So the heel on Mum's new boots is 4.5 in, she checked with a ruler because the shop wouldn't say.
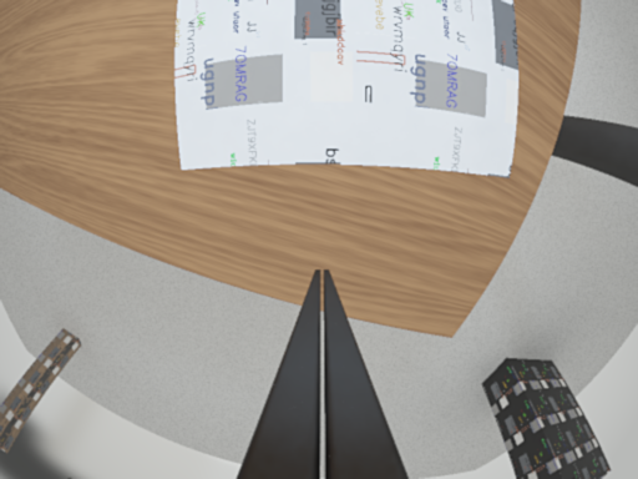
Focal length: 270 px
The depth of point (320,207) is 9 in.
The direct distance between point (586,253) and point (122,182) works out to 90 in.
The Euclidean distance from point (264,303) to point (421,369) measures 47 in.
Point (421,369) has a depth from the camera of 64 in.
